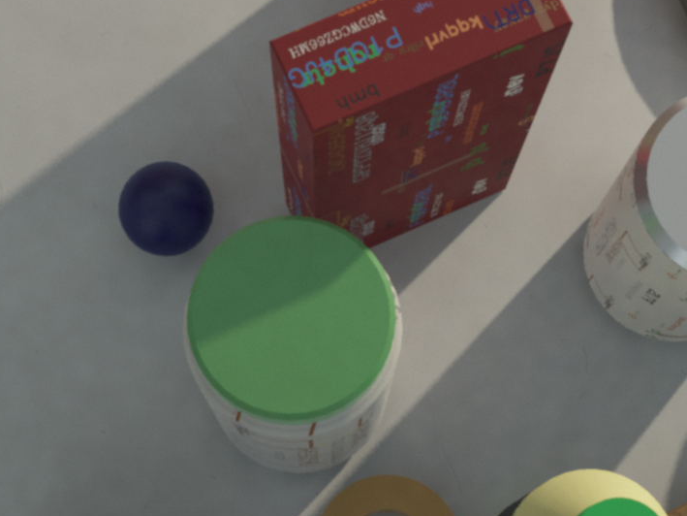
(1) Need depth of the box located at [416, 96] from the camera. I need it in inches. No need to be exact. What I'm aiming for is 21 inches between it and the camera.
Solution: 17
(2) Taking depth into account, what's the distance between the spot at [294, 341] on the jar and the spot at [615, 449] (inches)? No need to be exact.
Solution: 8
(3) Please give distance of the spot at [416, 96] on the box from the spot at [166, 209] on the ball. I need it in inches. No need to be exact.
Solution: 6
